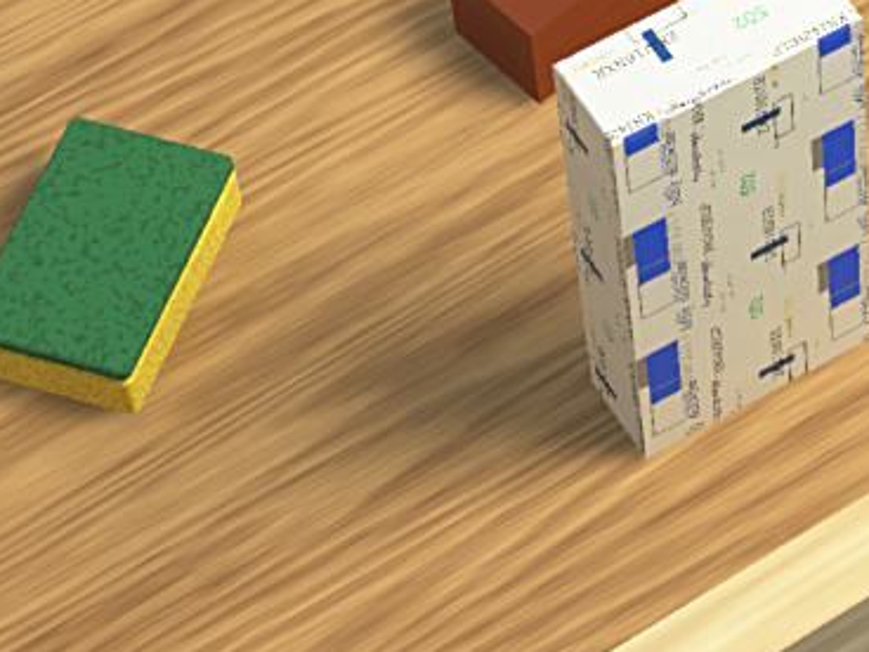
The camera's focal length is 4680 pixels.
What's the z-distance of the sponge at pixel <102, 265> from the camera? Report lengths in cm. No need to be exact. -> 161 cm
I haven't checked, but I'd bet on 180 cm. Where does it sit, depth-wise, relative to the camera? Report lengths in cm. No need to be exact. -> 161 cm
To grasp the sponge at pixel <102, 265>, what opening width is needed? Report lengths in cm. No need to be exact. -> 7 cm
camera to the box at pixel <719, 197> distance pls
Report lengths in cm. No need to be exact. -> 150 cm
